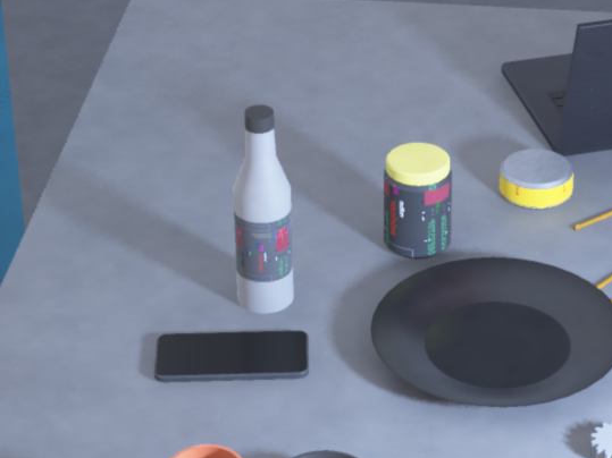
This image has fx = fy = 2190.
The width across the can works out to 0.08 m.
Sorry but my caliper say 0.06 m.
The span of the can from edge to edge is 0.06 m.
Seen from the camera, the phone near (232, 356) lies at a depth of 1.63 m.
